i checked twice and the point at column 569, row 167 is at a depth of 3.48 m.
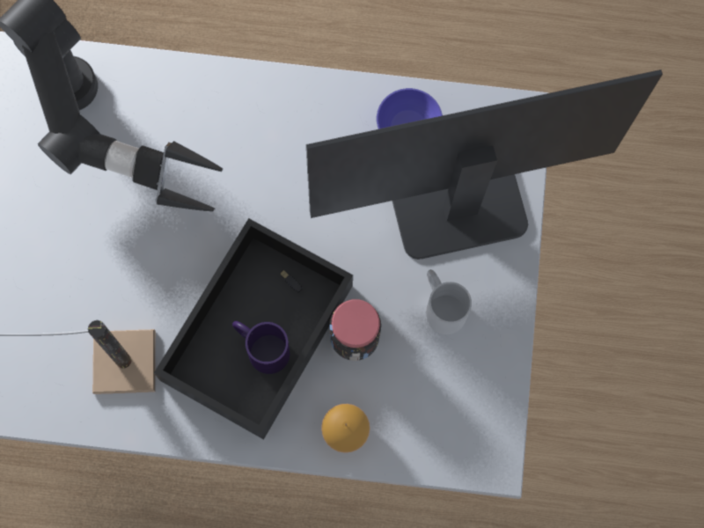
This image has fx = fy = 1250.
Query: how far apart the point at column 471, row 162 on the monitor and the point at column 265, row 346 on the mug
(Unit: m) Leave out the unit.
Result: 0.53
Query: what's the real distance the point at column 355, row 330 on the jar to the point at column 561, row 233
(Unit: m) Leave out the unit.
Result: 1.35
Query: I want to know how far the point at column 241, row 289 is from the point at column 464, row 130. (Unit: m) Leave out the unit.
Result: 0.58
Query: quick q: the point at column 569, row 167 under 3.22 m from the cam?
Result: no
